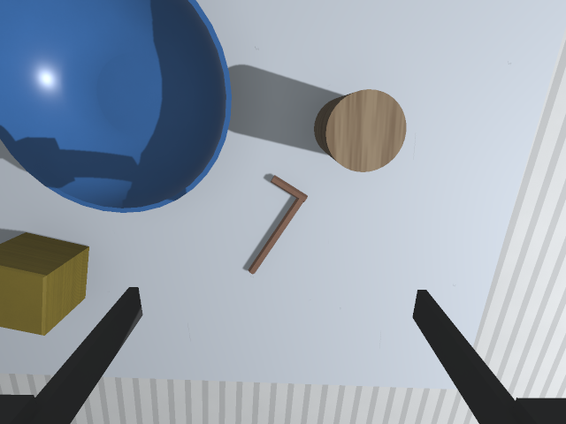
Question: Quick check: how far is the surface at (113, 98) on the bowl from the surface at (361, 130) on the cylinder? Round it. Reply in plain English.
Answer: Around 7 inches, point to point.

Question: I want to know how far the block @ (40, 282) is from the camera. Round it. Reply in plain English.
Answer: 8 inches or so.

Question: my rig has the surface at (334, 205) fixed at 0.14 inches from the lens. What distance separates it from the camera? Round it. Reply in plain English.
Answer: That 0.14 inches doesn't fit this picture. I'd estimate 9 inches.

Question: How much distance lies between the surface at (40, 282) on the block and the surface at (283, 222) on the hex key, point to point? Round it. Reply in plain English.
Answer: That's roughly 7 inches.

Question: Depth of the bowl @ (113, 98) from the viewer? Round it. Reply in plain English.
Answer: It's about 8 inches away.

